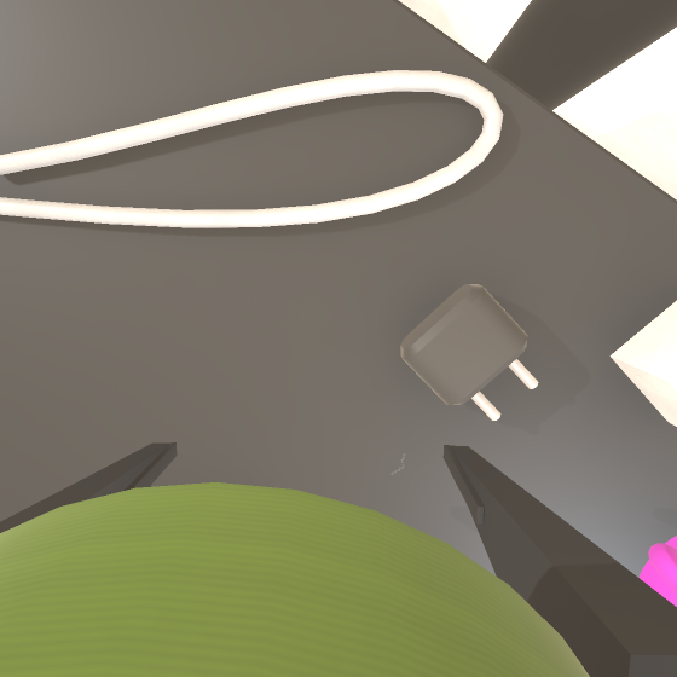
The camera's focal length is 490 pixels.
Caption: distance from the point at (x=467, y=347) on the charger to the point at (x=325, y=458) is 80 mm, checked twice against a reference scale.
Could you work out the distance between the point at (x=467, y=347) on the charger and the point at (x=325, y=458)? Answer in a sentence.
The direct distance between the point at (x=467, y=347) on the charger and the point at (x=325, y=458) works out to 80 mm.
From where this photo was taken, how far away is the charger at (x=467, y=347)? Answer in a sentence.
The z-distance from the camera to the charger at (x=467, y=347) is 176 mm.
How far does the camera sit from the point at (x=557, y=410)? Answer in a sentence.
The camera sees the point at (x=557, y=410) at a depth of 205 mm.
